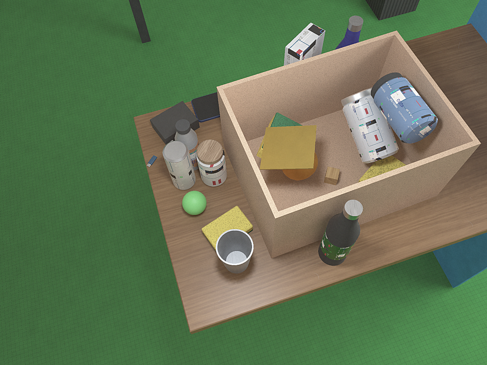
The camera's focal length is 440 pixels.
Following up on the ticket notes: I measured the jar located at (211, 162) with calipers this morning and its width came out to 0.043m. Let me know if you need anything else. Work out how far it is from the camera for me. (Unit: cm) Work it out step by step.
True size ~ 4.3 cm (given)
Edge pixels: (198, 165), (225, 160)
Apparent size = sqrt((225 - 198)**2 + (165 - 160)**2) = 27 px
Distance from the camera = focal length * true size / apparent size = 440 * 4.3 / 27 = 70.1 cm
